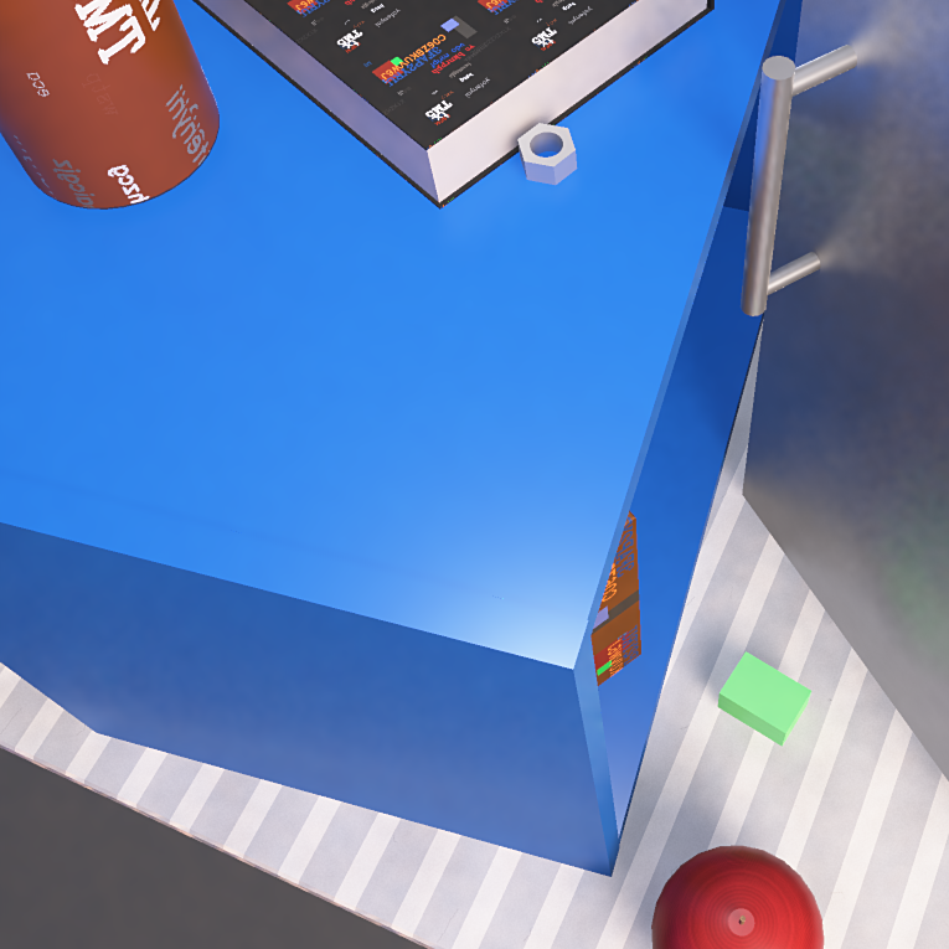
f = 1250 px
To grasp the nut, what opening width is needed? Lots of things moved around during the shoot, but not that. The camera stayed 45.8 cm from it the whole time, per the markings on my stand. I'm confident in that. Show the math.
Depth: about 45.8 cm (your figure)
Edges: (520, 157), (575, 149)
Size in pixels = sqrt((575 - 520)^2 + (157 - 149)^2) = 56 px
Real size = depth * size in pixels / focal length = 45.8 * 56 / 1250 = 2.1 cm
